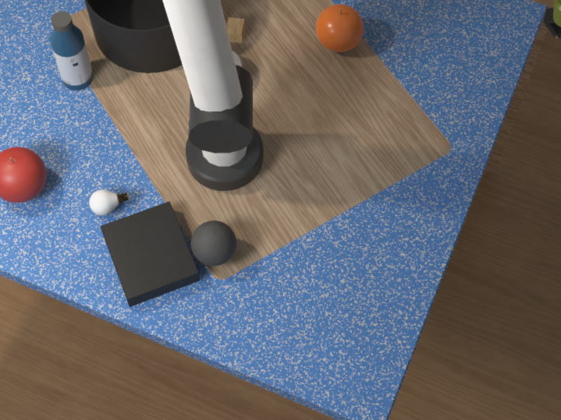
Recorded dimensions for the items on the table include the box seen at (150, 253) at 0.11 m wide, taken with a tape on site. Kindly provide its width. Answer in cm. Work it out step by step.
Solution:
Real size ≈ 11.0 cm (given)
Answer: 11.0 cm
